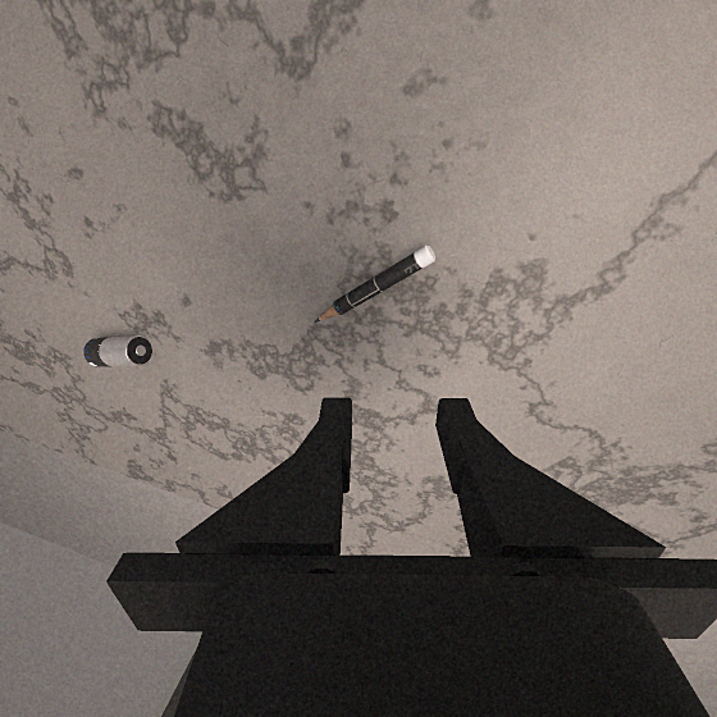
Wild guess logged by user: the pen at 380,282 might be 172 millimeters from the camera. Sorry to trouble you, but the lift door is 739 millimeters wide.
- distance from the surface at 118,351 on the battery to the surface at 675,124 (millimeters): 371
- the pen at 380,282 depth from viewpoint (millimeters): 213
